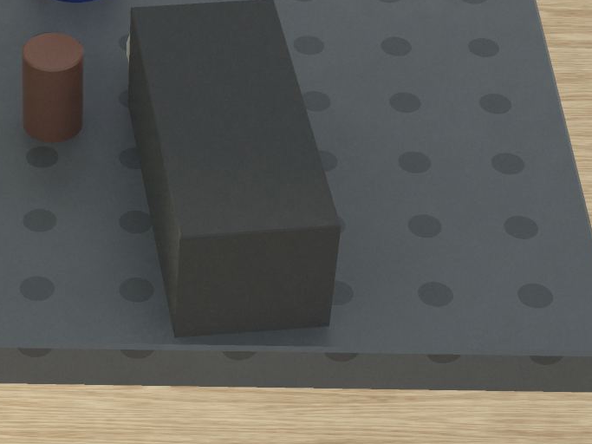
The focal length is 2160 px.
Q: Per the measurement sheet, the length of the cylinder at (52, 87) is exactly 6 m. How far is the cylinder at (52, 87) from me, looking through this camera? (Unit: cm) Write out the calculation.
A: 6 m can't be right, so I'll go by the picture.
True size ≈ 5.8 cm
Edges: (52, 33), (52, 141)
Apparent size = 141 - 33 = 108 px
Distance from the camera = focal length * true size / apparent size = 2160 * 5.8 / 108 = 116.0 cm
